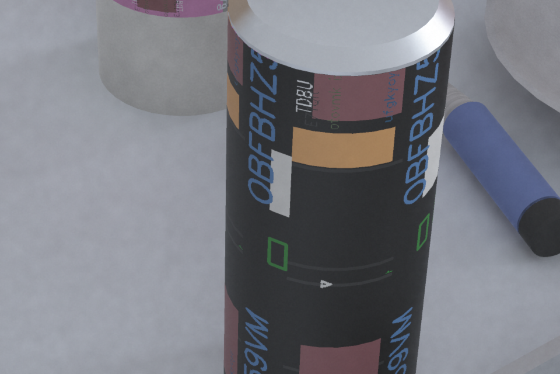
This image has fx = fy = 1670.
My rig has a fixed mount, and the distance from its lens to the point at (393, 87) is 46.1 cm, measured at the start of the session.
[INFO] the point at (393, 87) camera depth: 46.1 cm.
